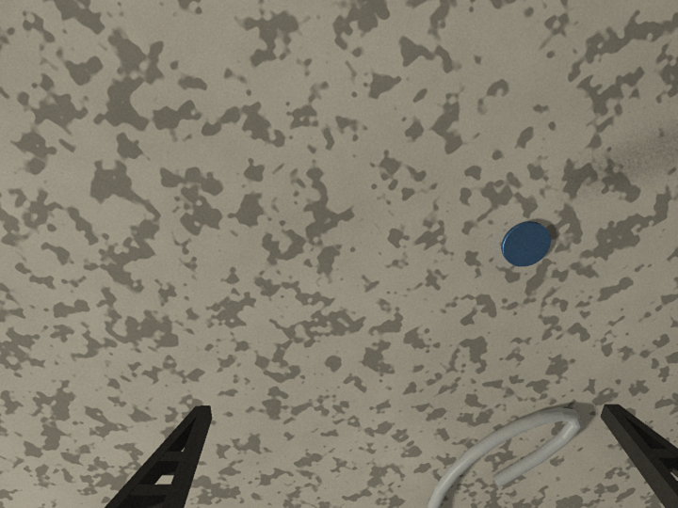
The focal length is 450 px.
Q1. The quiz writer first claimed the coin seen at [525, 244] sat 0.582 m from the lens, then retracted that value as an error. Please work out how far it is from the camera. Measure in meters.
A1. It's roughly 0.178 m from the lens.

